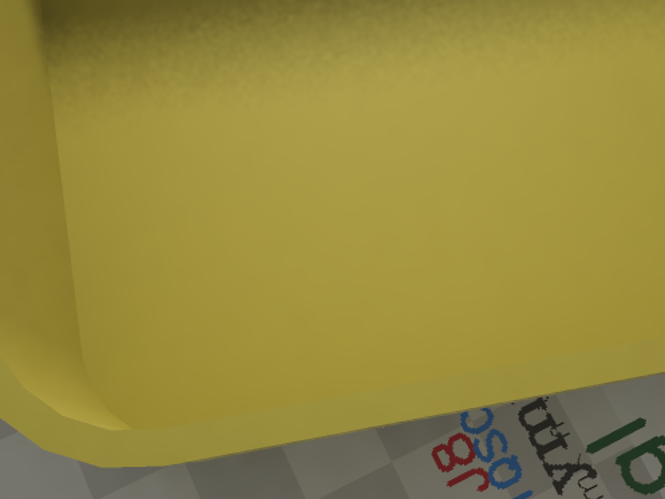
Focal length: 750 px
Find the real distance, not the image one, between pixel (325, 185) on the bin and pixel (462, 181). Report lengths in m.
~0.044 m.
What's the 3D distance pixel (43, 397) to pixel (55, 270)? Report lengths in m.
~0.069 m.
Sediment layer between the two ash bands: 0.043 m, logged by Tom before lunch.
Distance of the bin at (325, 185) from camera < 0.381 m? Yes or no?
Yes.
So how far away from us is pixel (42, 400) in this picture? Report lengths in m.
~0.138 m.
